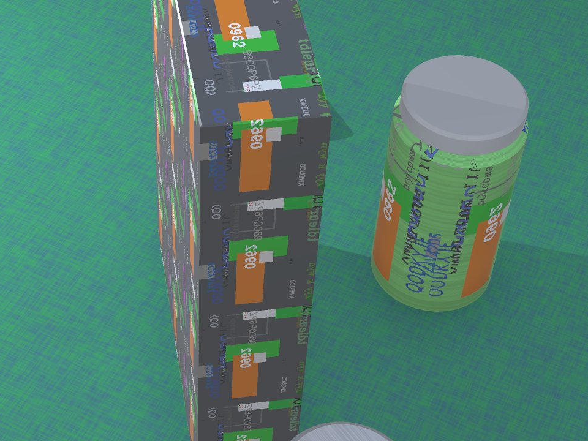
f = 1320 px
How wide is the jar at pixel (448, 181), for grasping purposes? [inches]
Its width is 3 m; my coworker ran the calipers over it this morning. 3 m can't be right. It looks like about 3 inches.
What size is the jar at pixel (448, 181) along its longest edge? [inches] 6.4 inches
